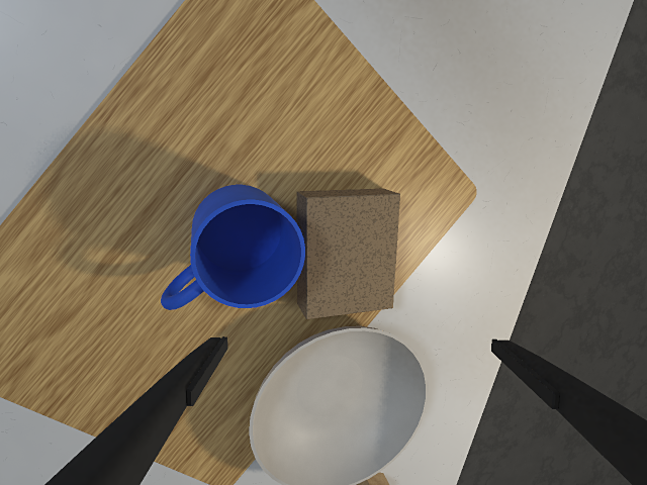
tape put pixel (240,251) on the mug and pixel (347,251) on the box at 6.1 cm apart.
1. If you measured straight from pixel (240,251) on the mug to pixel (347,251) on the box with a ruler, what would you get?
6.1 cm
